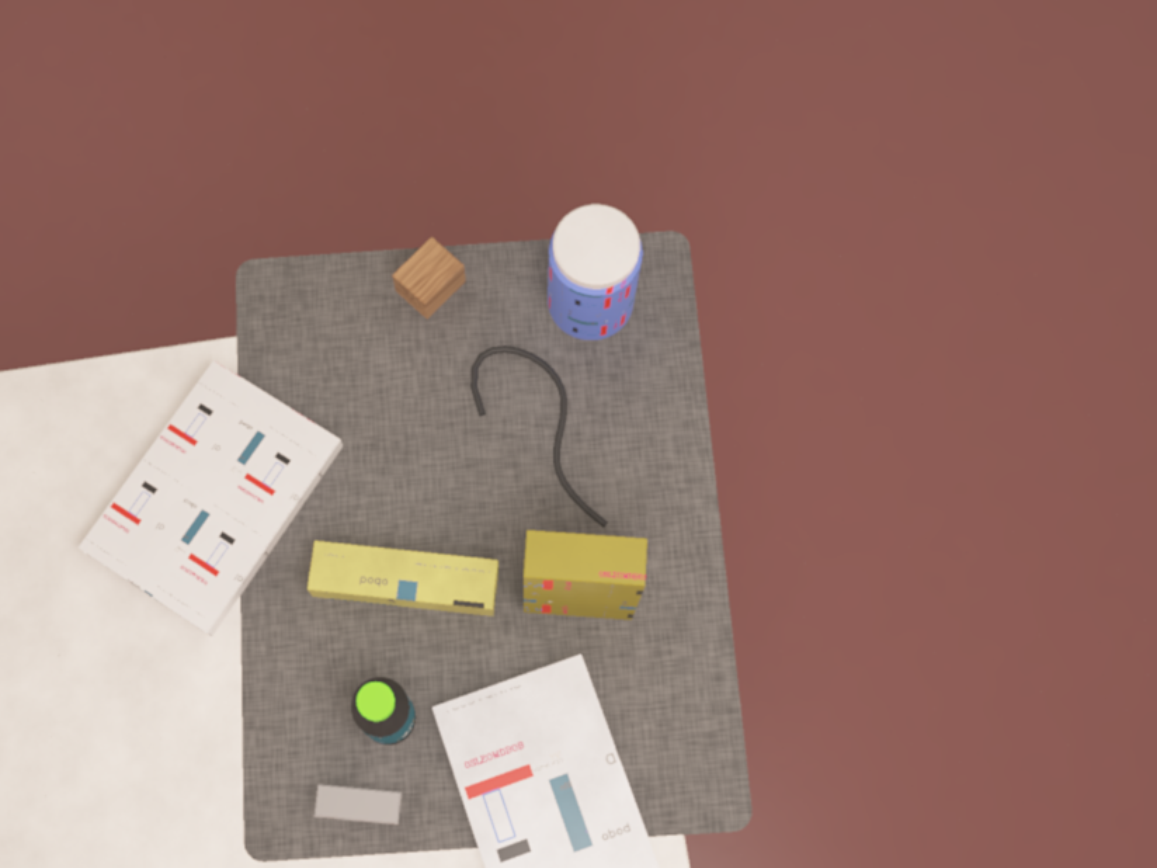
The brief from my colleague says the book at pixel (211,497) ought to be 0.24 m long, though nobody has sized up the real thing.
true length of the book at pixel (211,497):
0.21 m
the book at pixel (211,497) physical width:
0.15 m
